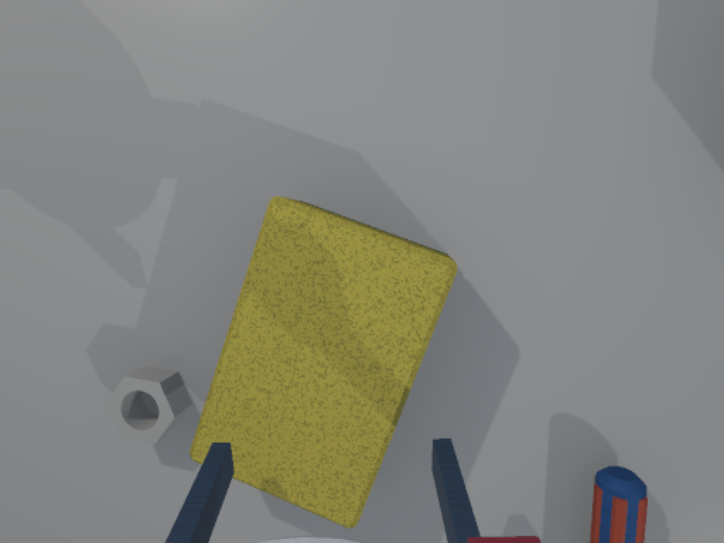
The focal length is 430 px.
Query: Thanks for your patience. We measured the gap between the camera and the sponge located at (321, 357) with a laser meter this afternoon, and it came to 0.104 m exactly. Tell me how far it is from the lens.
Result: 0.104 m
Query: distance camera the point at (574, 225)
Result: 0.113 m
